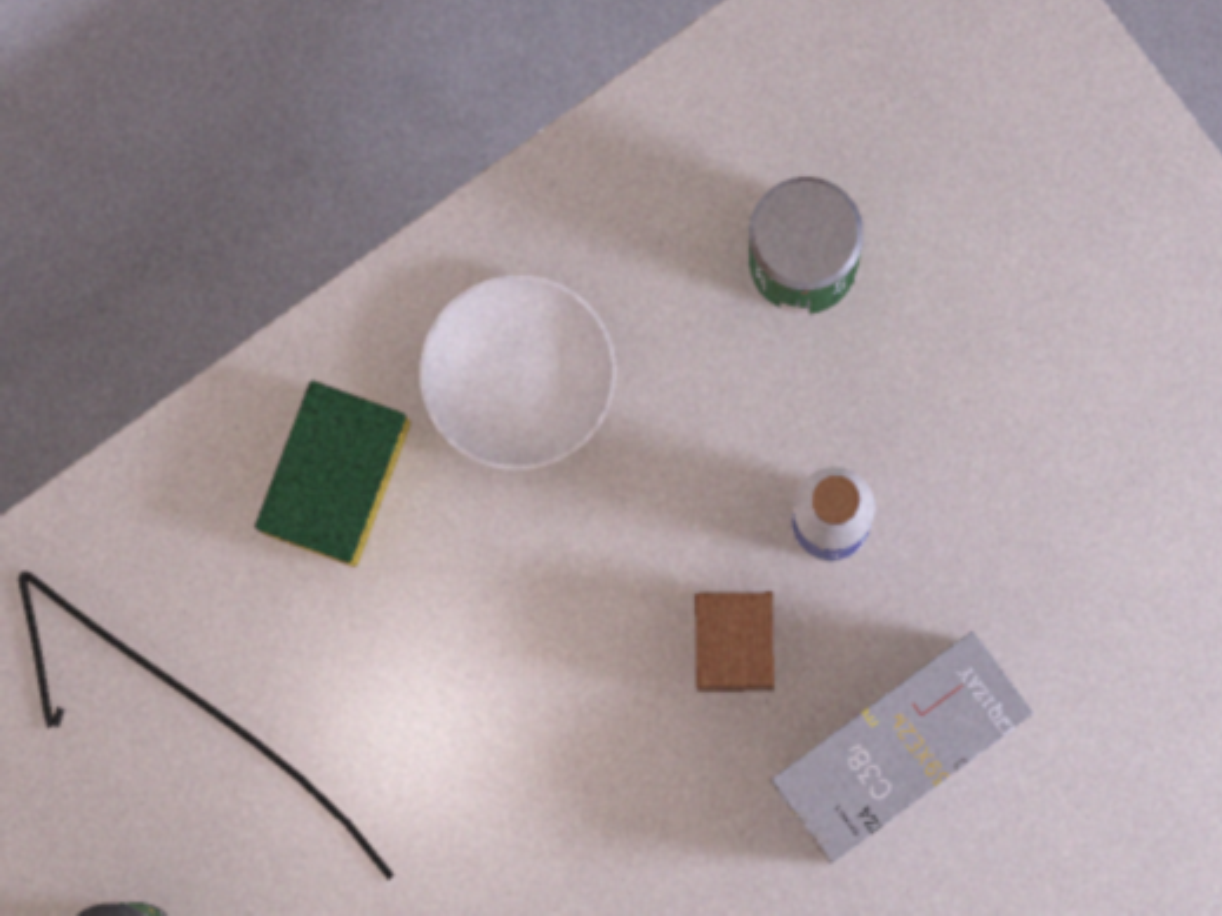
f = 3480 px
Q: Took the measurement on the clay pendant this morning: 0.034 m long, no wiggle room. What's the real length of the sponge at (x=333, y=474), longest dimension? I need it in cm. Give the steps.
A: Distance ~ 228.5 cm
Opposite edges: (304, 550), (360, 400)
Size in the image = sqrt((360 - 304)**2 + (550 - 400)**2) = 160 px
Physical size = distance * size in the image / focal length = 228.5 * 160 / 3480 = 10.5 cm
